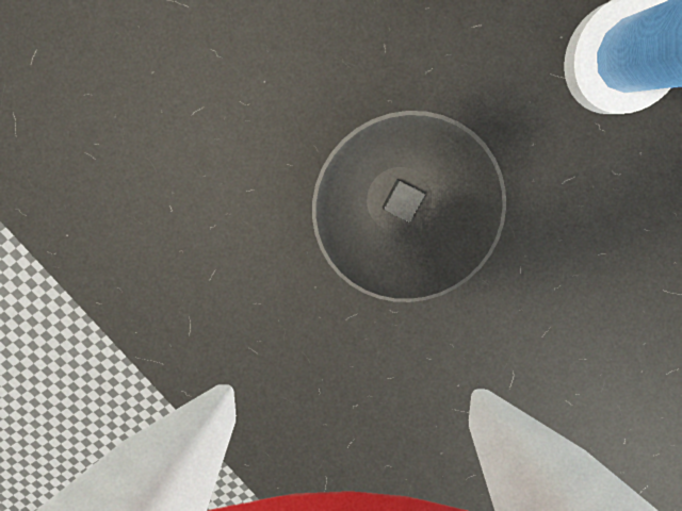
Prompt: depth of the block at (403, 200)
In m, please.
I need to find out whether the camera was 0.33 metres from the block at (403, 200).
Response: 0.38 metres.

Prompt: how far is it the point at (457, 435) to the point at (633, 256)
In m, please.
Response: 0.26 metres.

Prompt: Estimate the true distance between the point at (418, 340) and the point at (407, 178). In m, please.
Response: 0.17 metres.

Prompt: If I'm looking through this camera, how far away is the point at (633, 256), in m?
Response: 0.41 metres.

